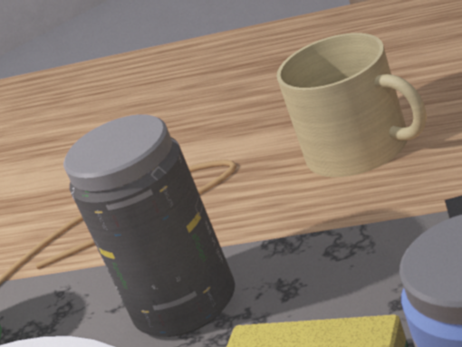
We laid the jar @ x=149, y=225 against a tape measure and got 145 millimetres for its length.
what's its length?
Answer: 145 millimetres
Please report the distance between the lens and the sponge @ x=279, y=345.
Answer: 645 millimetres
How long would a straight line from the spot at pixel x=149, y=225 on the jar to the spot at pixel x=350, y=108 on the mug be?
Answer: 193 millimetres
